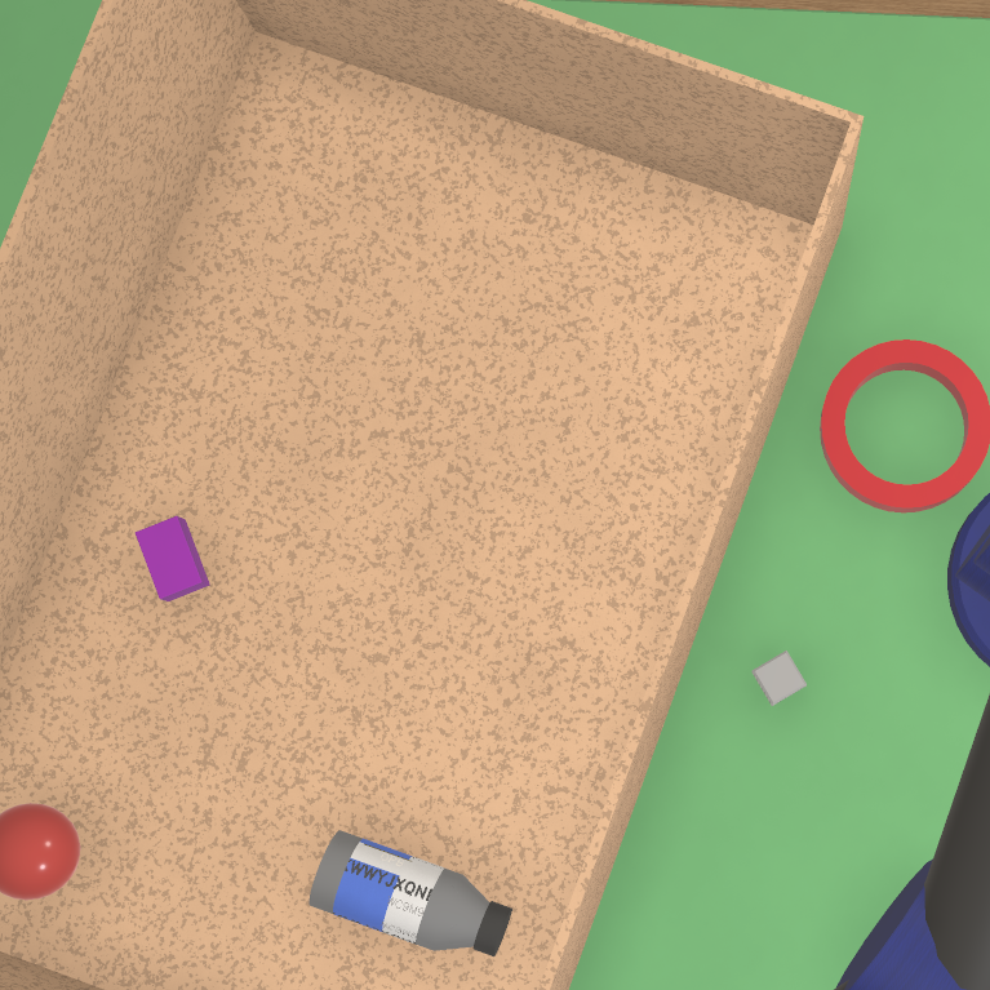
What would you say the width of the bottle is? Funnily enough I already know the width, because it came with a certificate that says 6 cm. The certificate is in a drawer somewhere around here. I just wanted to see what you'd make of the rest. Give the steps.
True size: about 6.0 cm (as stated)
So the width is 6.0 cm.
